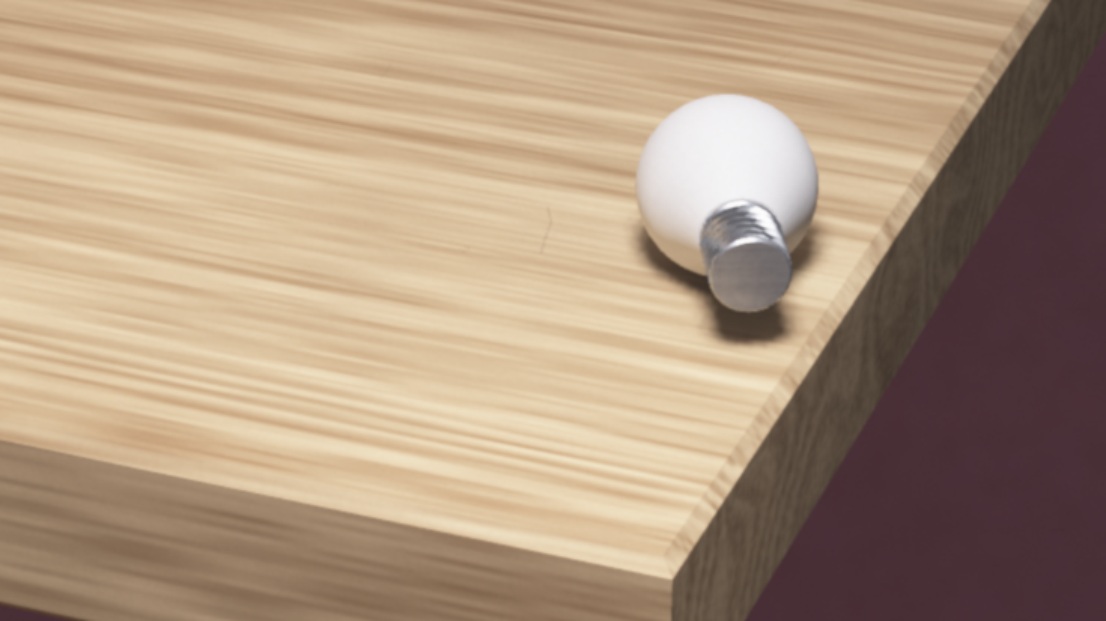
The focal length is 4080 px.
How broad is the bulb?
Around 0.026 metres across.
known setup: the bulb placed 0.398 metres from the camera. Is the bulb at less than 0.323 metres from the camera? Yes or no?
no
